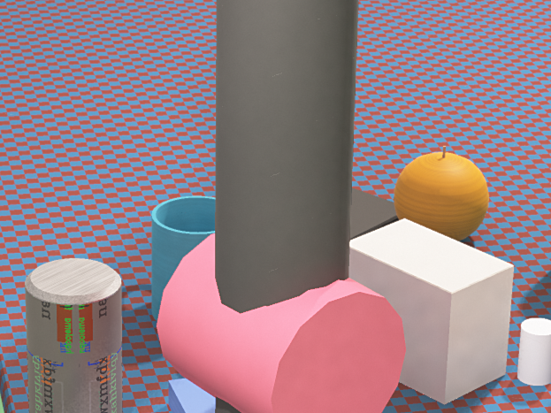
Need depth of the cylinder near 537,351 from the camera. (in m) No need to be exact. 1.6m
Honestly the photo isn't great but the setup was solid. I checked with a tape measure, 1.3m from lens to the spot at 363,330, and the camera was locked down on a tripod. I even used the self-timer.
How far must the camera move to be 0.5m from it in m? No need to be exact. 0.8m
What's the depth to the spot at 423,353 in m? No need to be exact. 1.5m
